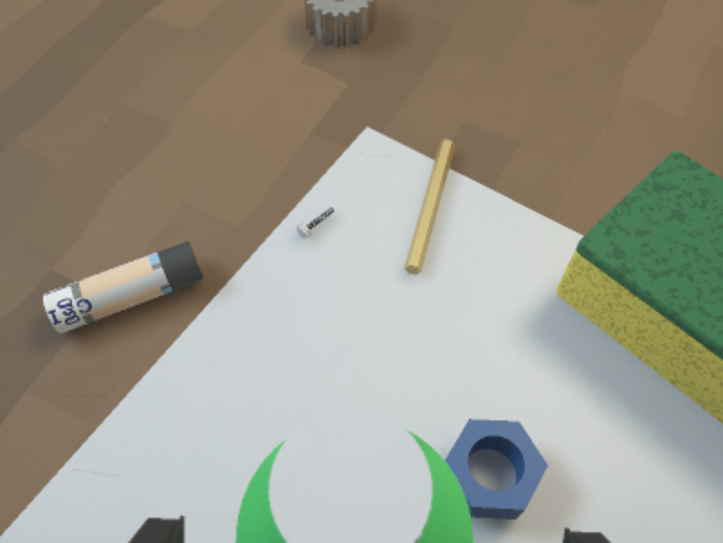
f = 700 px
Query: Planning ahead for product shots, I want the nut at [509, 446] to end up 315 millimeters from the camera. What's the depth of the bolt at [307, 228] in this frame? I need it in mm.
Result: 319
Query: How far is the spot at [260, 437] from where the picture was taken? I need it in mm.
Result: 276
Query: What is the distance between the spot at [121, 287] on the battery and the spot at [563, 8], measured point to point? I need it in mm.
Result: 288
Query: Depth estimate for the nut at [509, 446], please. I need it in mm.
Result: 262
